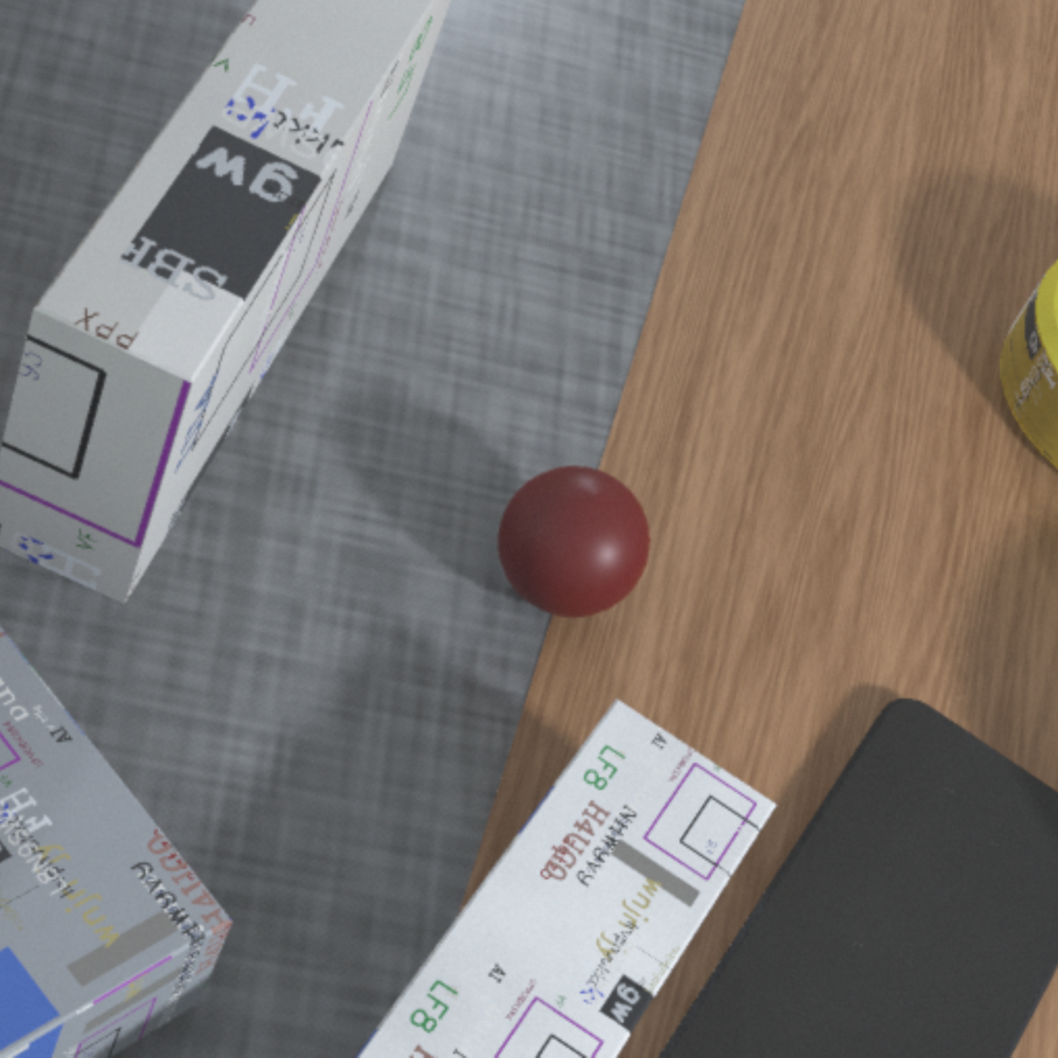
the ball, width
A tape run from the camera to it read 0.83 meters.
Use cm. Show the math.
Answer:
Distance ~ 83.0 cm (given)
Edges: (507, 508), (641, 575)
Span in pixels = sqrt((641 - 507)**2 + (575 - 508)**2) = 150 px
Focal length ~ 2690 px
Real span = distance * span in pixels / focal length = 83.0 * 150 / 2690 = 4.6 cm
